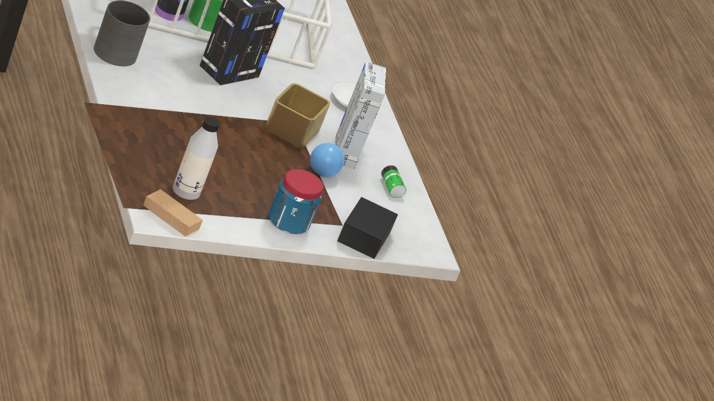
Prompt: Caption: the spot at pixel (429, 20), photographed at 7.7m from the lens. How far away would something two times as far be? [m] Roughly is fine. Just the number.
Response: 15.4

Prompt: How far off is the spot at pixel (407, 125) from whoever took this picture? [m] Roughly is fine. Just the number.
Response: 7.2

